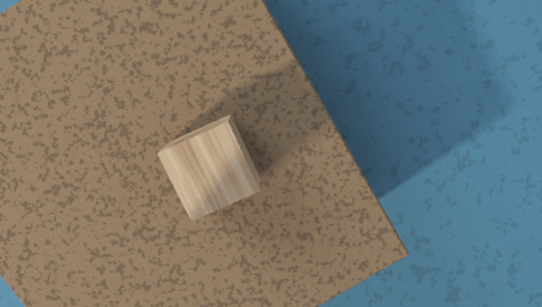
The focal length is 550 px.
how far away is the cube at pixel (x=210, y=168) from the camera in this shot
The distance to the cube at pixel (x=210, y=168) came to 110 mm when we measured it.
110 mm.
